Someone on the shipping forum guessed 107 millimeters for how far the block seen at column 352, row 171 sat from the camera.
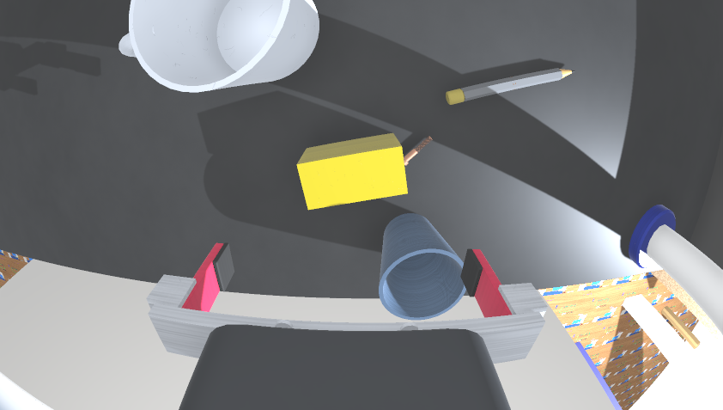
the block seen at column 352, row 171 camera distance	206 millimeters
